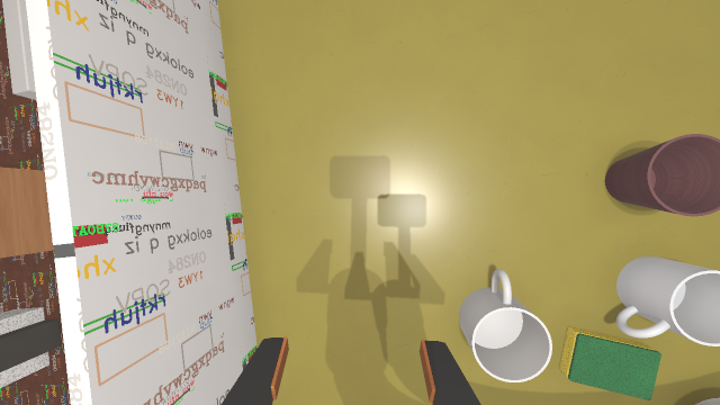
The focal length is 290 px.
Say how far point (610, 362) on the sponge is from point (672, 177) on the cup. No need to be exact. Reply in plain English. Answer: Looks like 25 cm.
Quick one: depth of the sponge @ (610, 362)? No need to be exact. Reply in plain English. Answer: 38 cm, roughly.
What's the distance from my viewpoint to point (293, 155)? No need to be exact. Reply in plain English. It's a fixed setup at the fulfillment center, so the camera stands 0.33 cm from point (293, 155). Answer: 0.33 cm can't be right. It looks like about 46 cm.
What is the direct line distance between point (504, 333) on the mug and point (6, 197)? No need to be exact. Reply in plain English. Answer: Around 130 cm.
